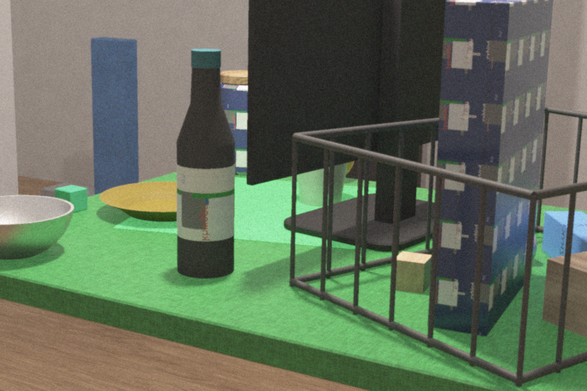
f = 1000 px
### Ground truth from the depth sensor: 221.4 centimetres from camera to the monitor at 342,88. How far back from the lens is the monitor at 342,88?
The depth is 221.4 centimetres.

